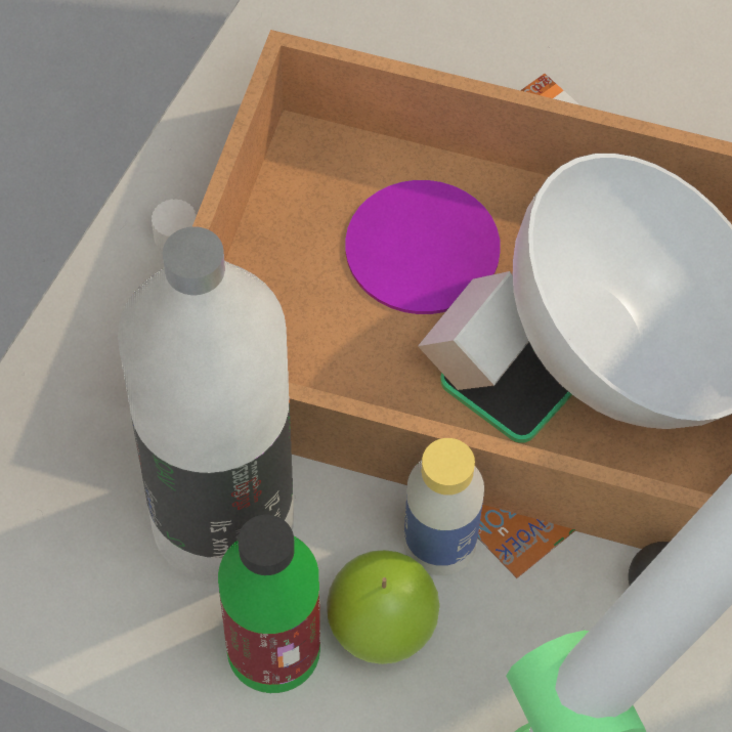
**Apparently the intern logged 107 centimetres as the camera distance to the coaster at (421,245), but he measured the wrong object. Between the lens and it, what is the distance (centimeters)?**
It's 140 centimetres away.

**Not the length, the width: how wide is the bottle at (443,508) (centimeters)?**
roughly 4 centimetres

